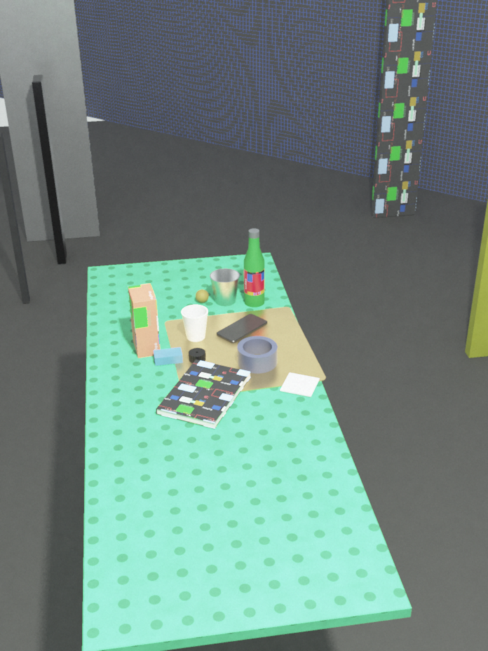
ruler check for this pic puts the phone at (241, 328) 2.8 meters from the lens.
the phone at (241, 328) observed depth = 2.8 meters
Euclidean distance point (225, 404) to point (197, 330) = 0.4 meters
